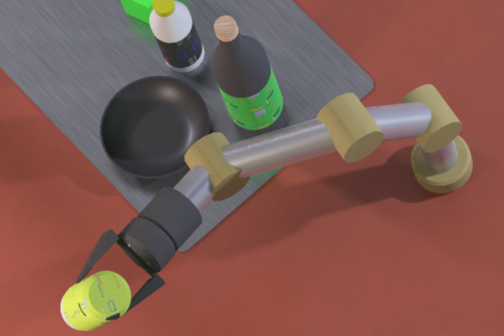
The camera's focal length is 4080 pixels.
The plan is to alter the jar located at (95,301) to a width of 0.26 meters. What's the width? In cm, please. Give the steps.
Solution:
Distance from the camera ≈ 520.3 cm
Endpoints: (84, 279), (106, 322)
Size in the image = √((106 - 84)² + (322 - 279)²) = 48 px
Real size = distance from the camera · size in the image / focal length = 520.3 · 48 / 4080 = 6.1 cm
